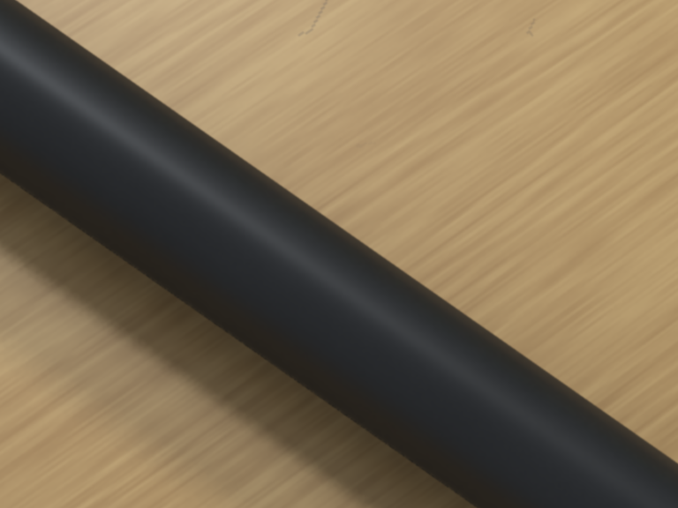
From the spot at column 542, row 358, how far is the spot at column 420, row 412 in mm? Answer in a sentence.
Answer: My estimate is 38 mm.
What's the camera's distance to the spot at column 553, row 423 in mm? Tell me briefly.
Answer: 517 mm from the camera.
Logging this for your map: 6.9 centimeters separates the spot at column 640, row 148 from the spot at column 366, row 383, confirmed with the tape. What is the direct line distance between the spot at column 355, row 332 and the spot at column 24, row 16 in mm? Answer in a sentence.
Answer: I get 68 mm.
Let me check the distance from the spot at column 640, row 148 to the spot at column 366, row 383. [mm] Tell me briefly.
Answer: From what you told me, 69 mm.
